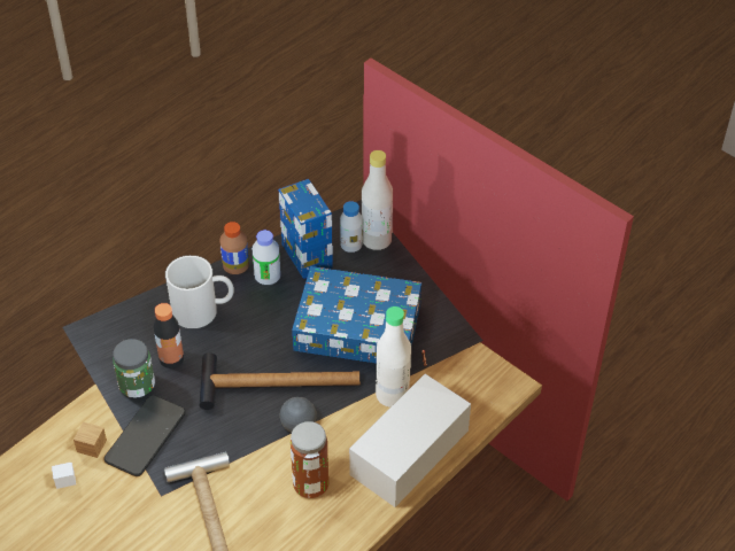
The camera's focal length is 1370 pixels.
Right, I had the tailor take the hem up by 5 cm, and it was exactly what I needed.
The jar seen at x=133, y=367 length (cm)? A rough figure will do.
11 cm.

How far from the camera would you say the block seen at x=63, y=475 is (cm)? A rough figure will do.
Estimated at 234 cm.

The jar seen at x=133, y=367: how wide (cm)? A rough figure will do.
Roughly 6 cm.

